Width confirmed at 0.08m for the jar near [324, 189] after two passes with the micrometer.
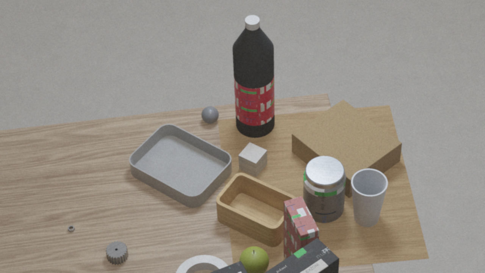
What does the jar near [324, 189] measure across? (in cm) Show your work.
True size = 8.0 cm (as stated)
So the width is 8.0 cm.
